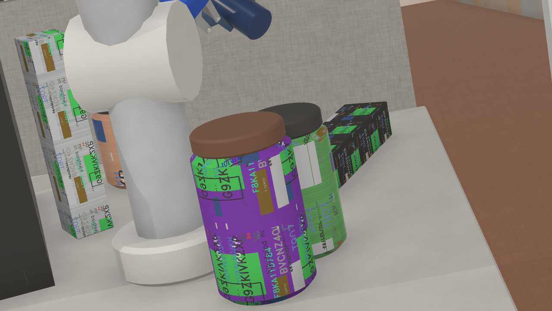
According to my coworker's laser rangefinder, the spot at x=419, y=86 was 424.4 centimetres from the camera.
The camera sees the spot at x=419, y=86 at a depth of 424.4 centimetres.
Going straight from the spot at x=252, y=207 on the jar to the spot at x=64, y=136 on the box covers 30.4 centimetres.
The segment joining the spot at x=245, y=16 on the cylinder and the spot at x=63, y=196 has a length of 27.3 centimetres.
